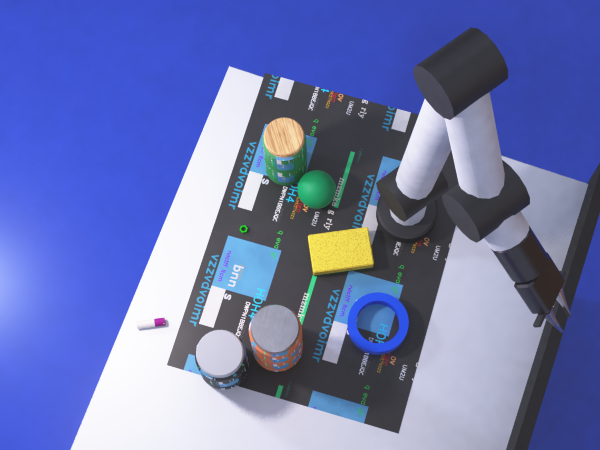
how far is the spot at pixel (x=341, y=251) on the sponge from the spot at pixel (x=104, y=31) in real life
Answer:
The straight-line distance between the spot at pixel (x=341, y=251) on the sponge and the spot at pixel (x=104, y=31) is 127 cm.
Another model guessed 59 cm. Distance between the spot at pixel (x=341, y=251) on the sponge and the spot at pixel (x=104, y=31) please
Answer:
The segment joining the spot at pixel (x=341, y=251) on the sponge and the spot at pixel (x=104, y=31) has a length of 127 cm.
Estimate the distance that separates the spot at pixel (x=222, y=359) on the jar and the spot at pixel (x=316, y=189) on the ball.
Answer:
The vector from the spot at pixel (x=222, y=359) on the jar to the spot at pixel (x=316, y=189) on the ball has a length of 35 cm.
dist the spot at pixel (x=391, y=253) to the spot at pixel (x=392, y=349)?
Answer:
Measured in 3D, the distance from the spot at pixel (x=391, y=253) to the spot at pixel (x=392, y=349) is 18 cm.
